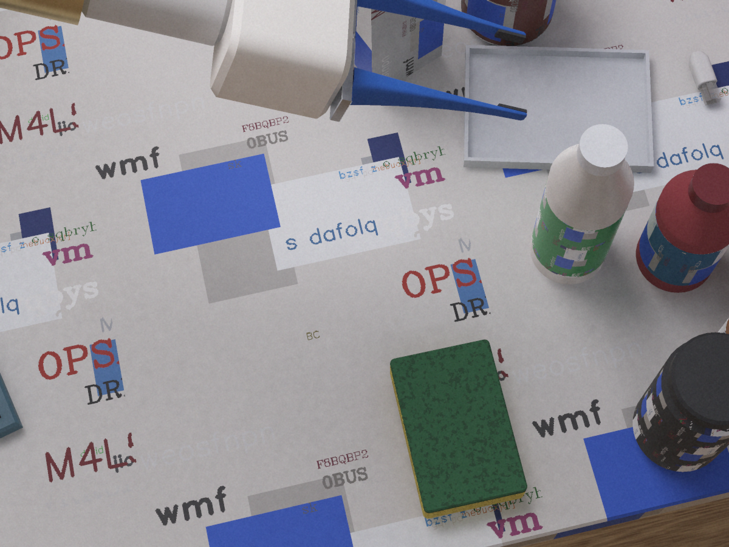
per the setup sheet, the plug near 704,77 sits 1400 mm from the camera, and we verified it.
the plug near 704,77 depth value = 1400 mm.
